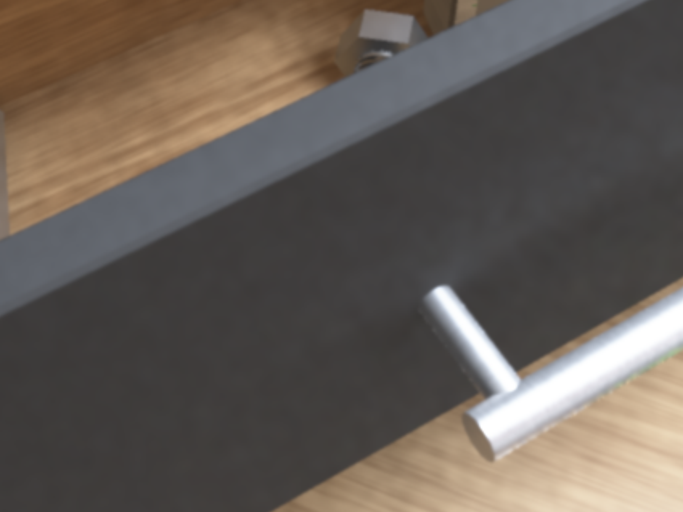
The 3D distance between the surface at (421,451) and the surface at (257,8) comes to 0.201 meters.
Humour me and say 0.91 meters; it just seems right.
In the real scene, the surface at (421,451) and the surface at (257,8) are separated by 0.201 meters, point to point.
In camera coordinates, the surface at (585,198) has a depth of 0.252 meters.
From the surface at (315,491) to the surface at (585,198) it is 0.258 meters.
